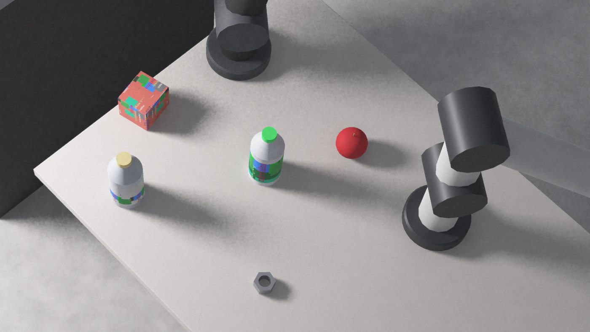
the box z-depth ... 2.37m
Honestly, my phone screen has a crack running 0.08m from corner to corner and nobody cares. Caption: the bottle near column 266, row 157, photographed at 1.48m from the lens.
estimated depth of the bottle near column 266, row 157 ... 1.48m
